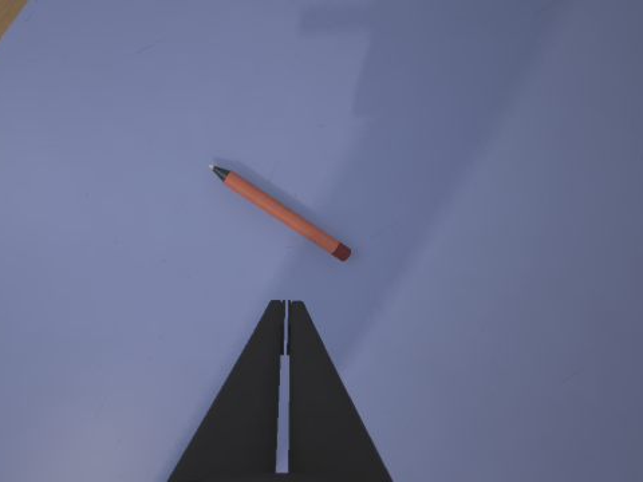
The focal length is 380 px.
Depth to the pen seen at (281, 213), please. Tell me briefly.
It's 25.1 cm away.
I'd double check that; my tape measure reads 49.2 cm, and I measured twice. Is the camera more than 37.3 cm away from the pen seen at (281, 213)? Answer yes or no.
Yes.
